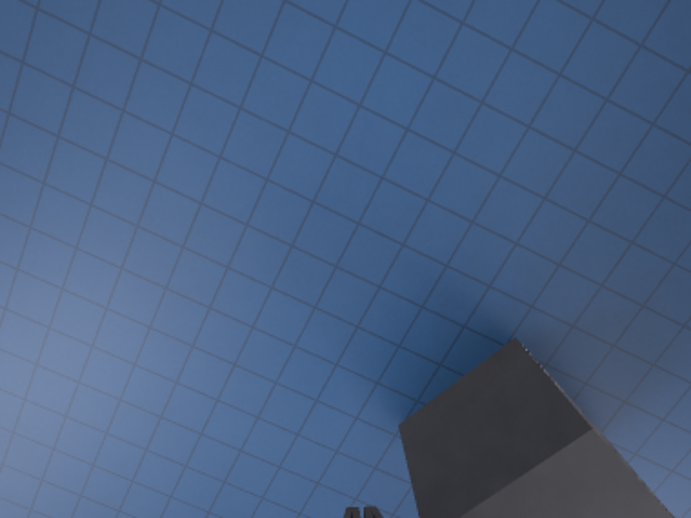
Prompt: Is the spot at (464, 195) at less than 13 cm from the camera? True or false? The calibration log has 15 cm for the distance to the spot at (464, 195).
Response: false

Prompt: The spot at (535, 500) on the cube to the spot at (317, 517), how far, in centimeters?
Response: 8.9 cm

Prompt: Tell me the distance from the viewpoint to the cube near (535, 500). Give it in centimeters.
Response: 12.2 cm

